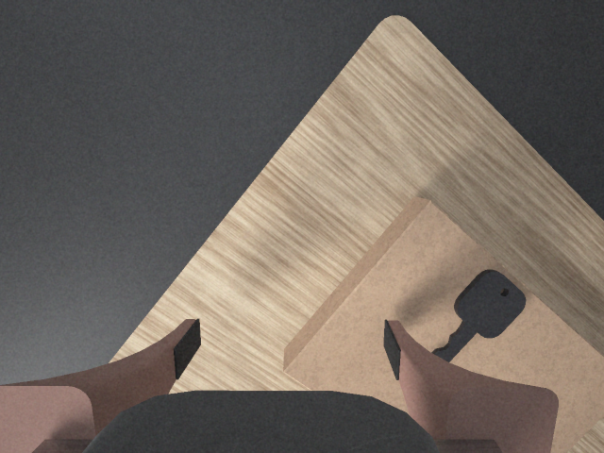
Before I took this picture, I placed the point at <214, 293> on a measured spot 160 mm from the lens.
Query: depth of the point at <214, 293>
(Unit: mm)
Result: 160 mm.
